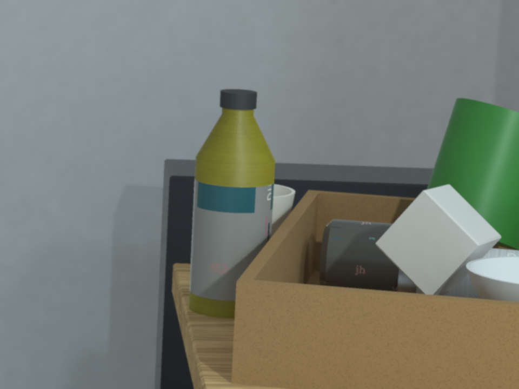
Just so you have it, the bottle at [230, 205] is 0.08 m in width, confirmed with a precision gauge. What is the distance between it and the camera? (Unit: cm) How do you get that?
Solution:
Actual size ~ 8.0 cm (from the question)
Edges: (193, 201), (272, 205)
Size in the image = sqrt((272 - 193)**2 + (205 - 201)**2) = 79 px
Focal length ~ 1970 px
Distance = focal length * actual size / size in the image = 1970 * 8.0 / 79 = 199.5 cm
